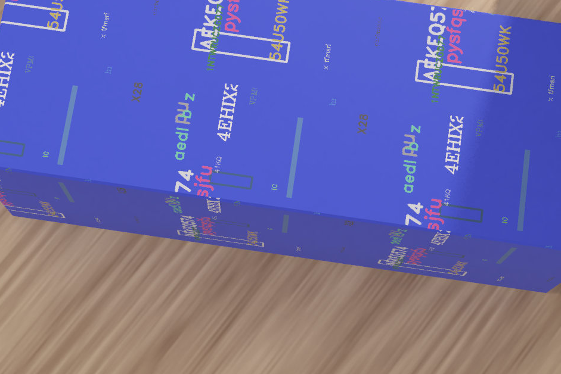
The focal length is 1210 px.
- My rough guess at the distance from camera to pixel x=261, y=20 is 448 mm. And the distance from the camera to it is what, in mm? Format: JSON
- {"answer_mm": 400}
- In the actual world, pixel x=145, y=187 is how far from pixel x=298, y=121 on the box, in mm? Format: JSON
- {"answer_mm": 54}
